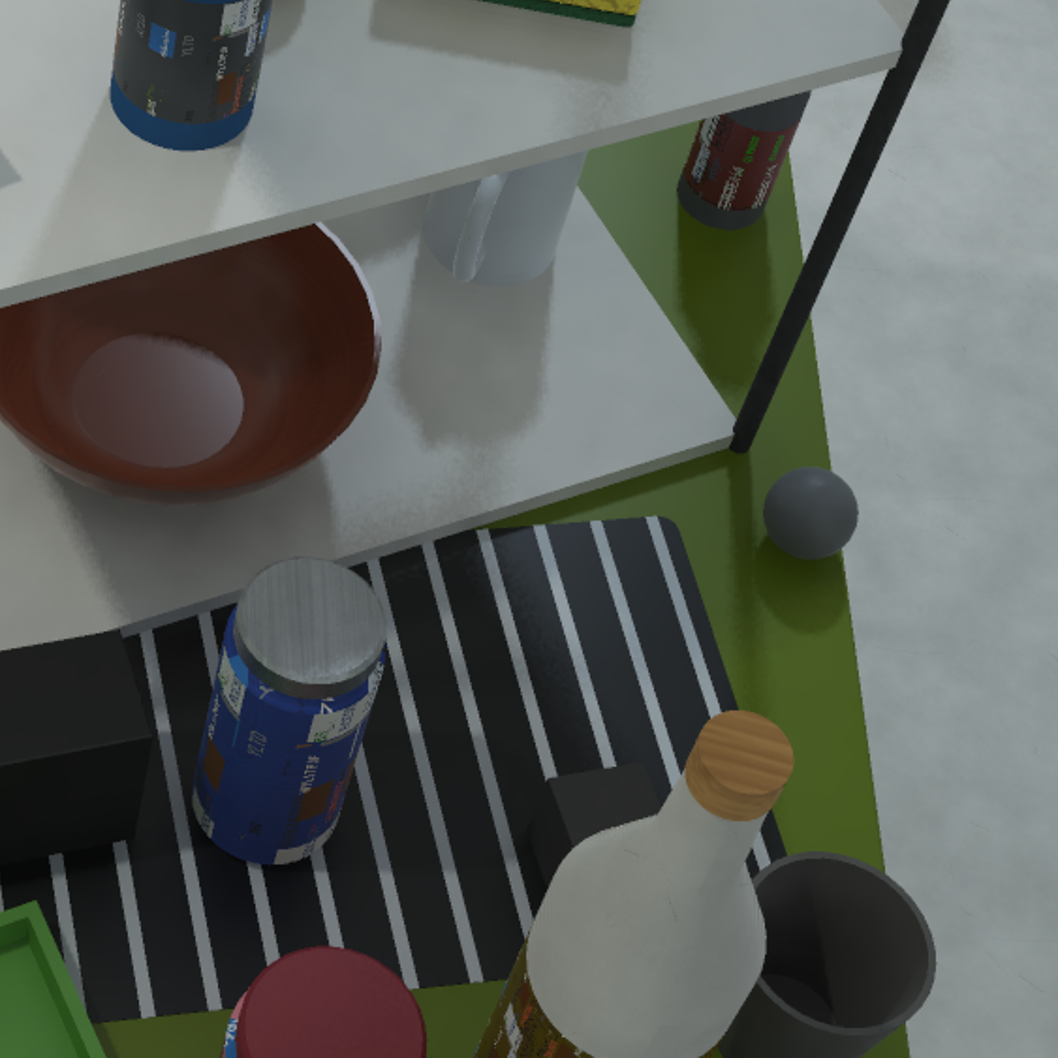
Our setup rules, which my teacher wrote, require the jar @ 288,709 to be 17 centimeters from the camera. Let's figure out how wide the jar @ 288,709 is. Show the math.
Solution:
Depth ~ 106.5 cm
Edges: (213, 692), (363, 729)
Span in the image = sqrt((363 - 213)**2 + (729 - 692)**2) = 154 px
Focal length ~ 2720 px
Physical span = depth * span in the image / focal length = 106.5 * 154 / 2720 = 6.0 cm
